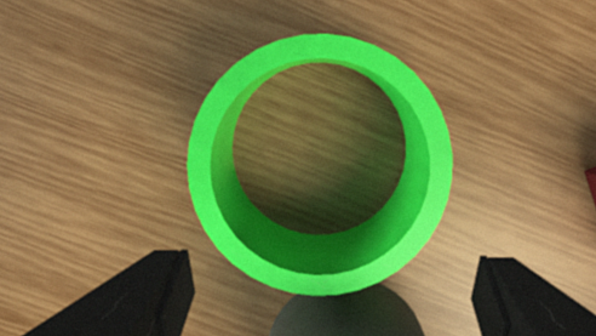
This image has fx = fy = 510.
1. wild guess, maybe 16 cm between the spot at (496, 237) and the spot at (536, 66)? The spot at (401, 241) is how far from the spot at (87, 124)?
14.2 cm.
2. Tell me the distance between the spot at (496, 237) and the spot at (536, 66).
7.7 cm.
